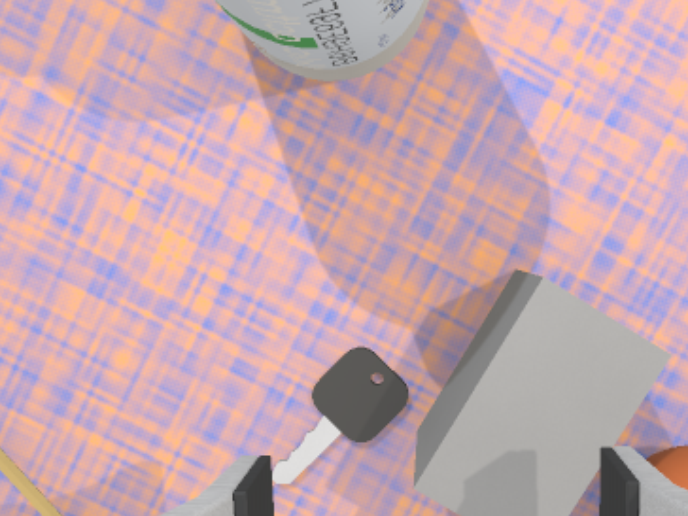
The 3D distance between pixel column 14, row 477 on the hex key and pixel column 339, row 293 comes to 0.117 meters.
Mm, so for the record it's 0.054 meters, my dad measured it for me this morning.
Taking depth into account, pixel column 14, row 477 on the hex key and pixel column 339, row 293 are 0.054 meters apart.
